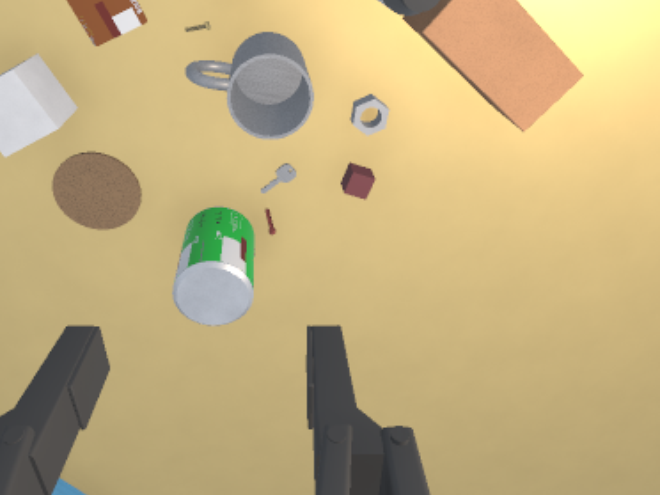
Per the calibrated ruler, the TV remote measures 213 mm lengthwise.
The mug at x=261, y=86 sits 486 mm from the camera.
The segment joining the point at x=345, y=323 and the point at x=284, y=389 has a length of 133 mm.
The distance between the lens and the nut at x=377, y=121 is 514 mm.
